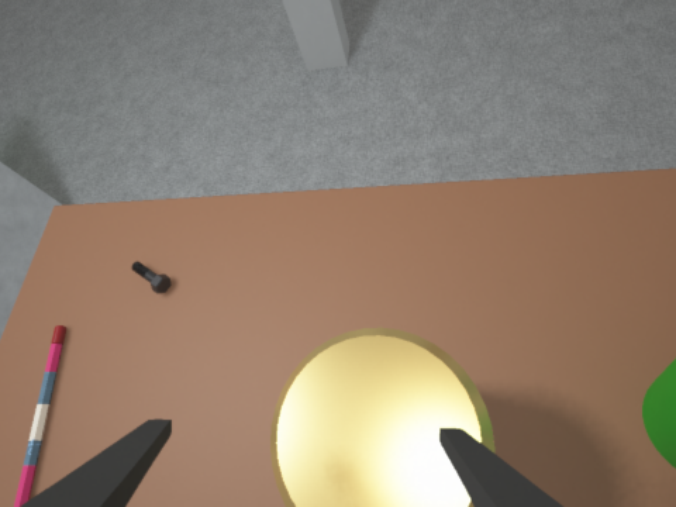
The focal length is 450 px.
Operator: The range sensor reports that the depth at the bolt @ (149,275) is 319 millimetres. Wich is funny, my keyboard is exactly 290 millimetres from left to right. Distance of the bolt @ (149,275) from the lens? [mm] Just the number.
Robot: 319
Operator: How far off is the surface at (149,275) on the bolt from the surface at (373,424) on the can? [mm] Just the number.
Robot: 229
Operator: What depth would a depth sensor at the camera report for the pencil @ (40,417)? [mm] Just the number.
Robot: 293
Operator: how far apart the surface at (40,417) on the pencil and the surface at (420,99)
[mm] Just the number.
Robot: 1398
